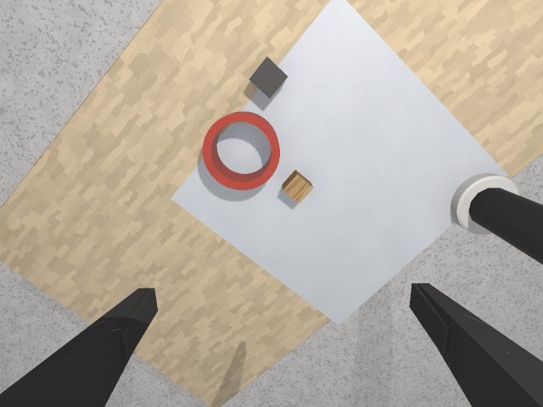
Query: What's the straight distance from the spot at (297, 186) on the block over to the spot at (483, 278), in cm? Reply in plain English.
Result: It's about 138.4 centimeters.
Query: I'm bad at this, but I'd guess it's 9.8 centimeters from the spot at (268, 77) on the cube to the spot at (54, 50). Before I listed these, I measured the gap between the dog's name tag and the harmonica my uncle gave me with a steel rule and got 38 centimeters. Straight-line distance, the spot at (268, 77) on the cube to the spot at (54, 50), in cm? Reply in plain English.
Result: About 110.3 centimeters apart.
